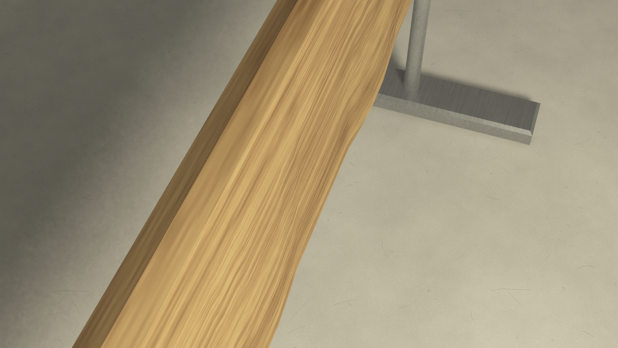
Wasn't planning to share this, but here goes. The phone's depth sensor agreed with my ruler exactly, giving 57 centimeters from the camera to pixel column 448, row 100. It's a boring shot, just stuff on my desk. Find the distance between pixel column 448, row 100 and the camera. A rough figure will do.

57 centimeters

